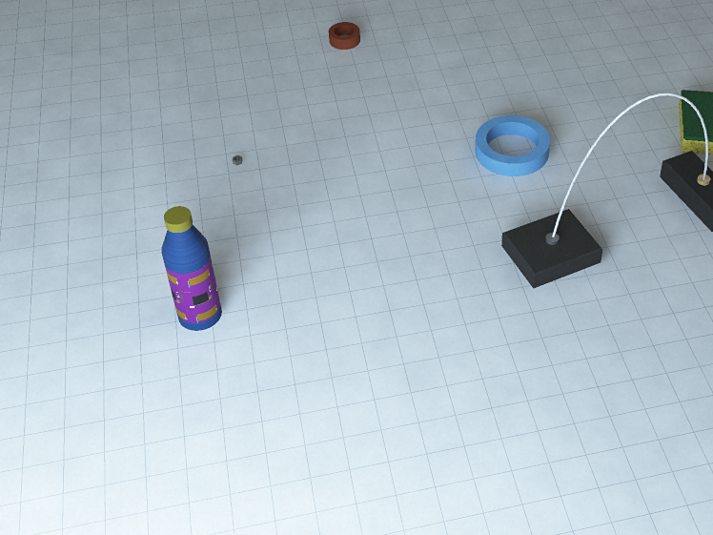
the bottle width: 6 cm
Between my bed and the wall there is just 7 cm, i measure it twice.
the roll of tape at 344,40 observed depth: 206 cm
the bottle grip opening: 6 cm
